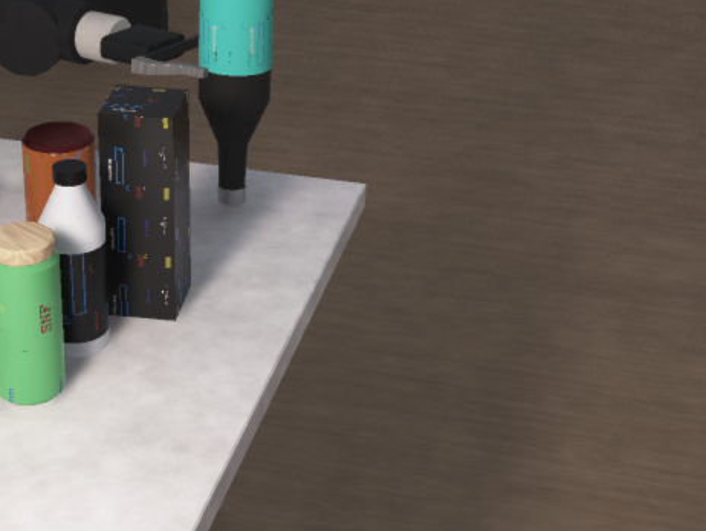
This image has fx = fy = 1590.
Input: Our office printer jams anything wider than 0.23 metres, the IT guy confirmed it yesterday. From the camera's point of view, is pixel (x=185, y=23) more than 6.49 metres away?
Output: No
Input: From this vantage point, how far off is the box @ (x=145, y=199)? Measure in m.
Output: Roughly 1.44 metres
